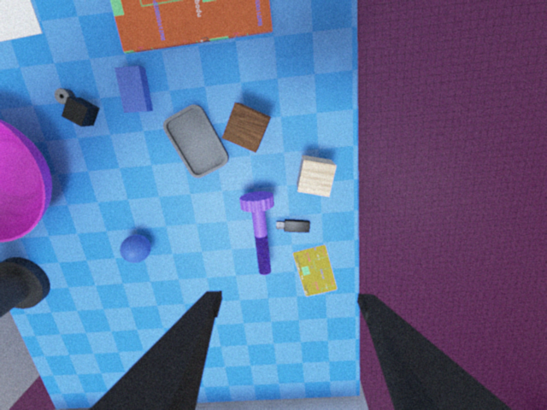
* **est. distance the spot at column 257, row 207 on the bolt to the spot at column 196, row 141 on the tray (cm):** 12.8
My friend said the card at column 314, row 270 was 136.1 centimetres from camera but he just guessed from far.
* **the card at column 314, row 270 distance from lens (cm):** 46.3
